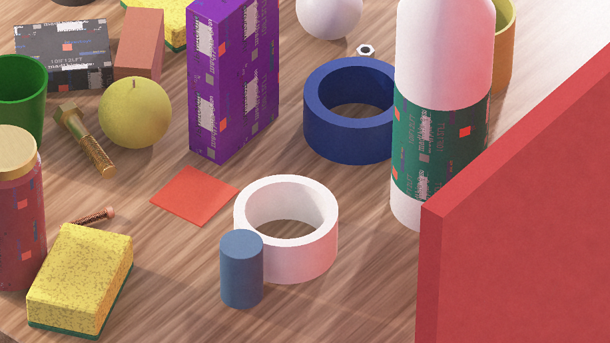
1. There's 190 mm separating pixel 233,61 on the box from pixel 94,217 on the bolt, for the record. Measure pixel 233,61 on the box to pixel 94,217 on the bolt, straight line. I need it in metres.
0.19 m.
